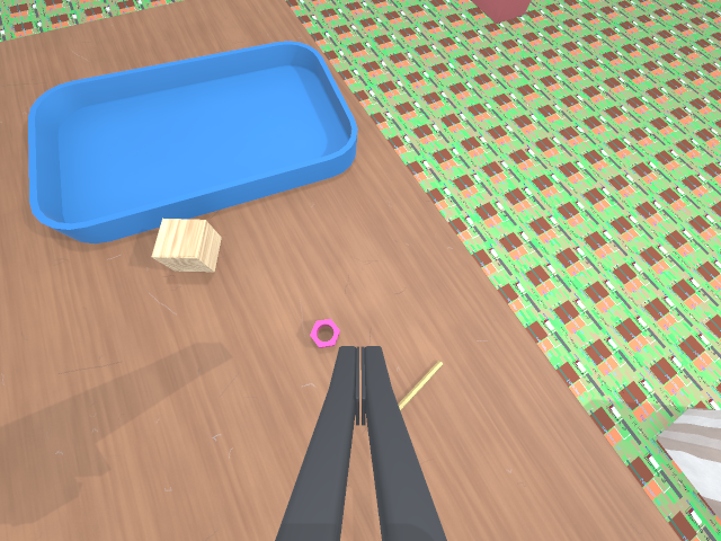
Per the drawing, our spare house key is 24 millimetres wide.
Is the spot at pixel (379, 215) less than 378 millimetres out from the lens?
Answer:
yes
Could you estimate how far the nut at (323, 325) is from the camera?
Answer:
approx. 210 millimetres
